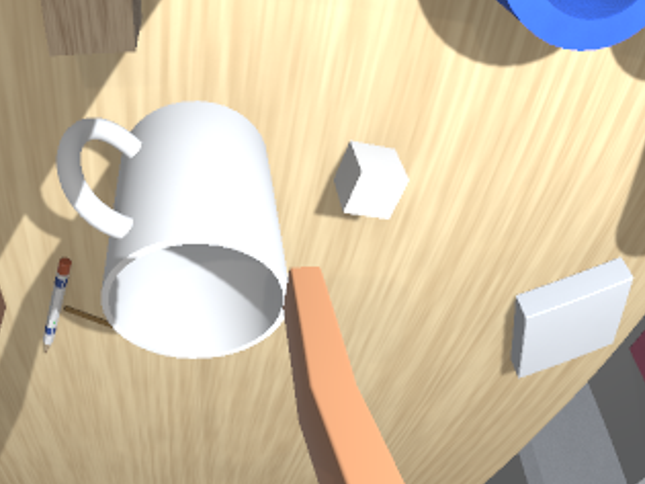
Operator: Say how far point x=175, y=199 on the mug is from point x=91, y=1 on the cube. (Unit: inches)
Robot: approximately 3.3 in
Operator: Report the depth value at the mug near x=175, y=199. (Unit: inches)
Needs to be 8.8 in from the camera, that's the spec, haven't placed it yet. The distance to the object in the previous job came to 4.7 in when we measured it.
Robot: approximately 8.5 in
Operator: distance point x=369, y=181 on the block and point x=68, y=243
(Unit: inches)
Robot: approximately 7.1 in
